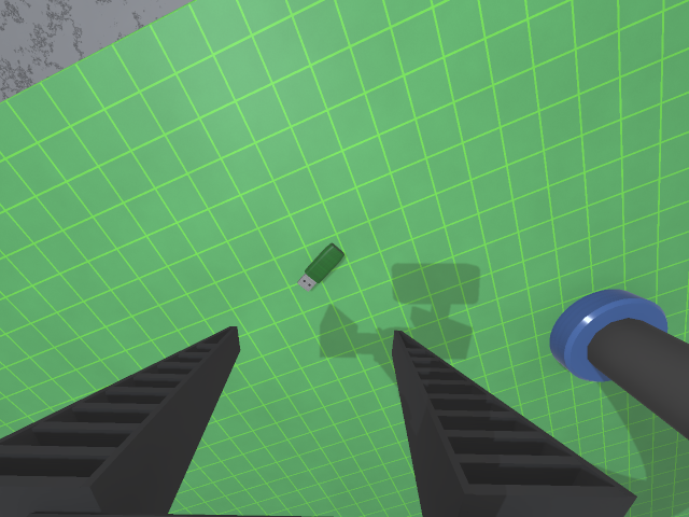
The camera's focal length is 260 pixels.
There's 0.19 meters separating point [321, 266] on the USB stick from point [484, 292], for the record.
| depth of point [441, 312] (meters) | 0.3 |
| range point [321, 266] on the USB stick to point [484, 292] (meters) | 0.19 |
